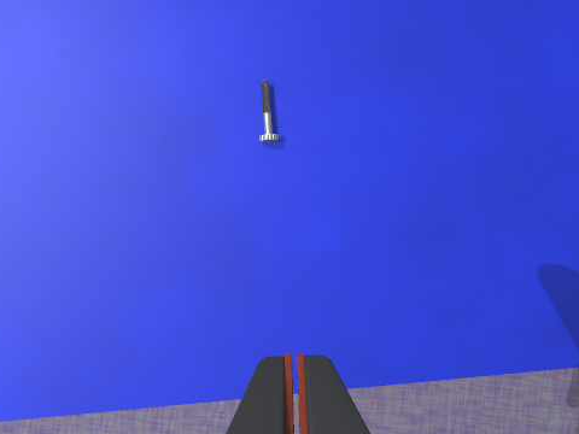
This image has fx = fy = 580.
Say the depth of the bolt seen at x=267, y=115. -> Roughly 284 mm
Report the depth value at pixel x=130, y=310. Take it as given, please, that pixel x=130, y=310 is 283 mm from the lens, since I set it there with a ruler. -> 283 mm
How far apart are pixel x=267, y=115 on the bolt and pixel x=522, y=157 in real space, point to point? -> Roughly 137 mm
